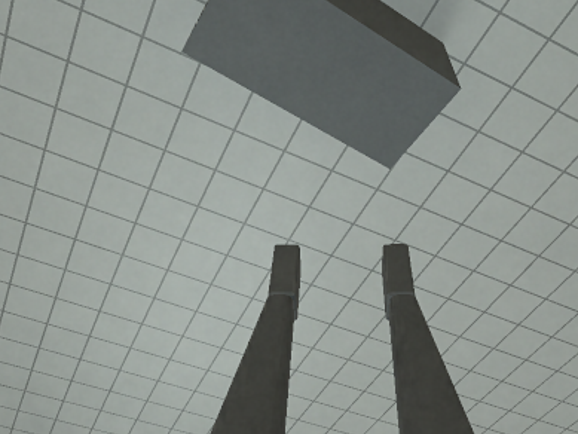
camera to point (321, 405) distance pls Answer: Its depth is about 33 centimetres.
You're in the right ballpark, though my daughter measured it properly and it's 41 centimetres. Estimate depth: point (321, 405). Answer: From what you told me, 41 centimetres.
